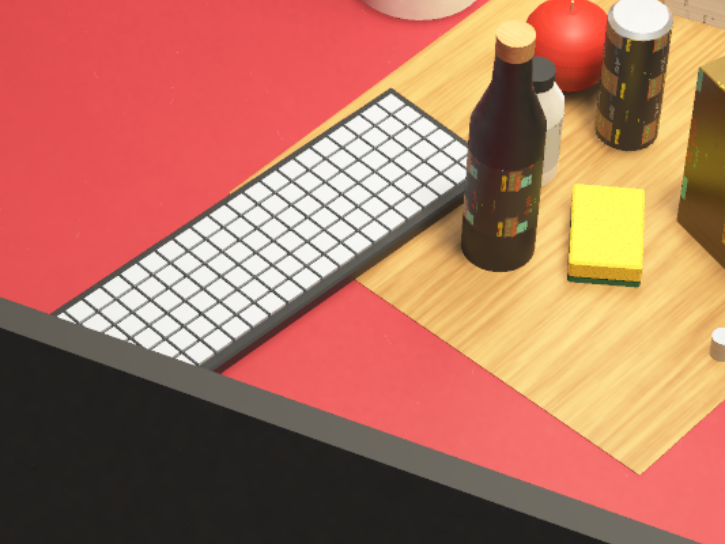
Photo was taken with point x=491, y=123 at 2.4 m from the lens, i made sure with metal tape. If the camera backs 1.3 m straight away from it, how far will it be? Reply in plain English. That would be 3.7 m.
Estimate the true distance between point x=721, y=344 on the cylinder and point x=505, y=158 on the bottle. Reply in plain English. Straight line: 0.22 m.
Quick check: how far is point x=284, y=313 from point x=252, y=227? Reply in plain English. I get 0.09 m.
